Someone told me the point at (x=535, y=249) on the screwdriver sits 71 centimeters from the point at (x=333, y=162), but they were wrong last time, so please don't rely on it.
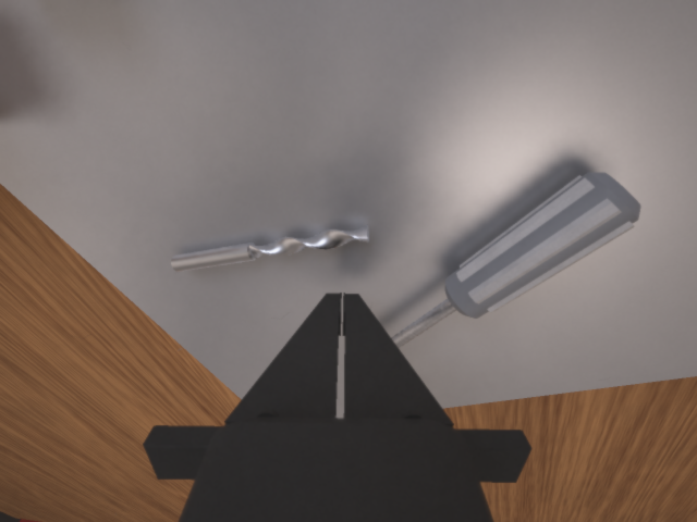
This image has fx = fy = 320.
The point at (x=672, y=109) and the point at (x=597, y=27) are 3.6 centimeters apart.
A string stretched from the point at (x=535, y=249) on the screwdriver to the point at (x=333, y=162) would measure 7.9 centimeters.
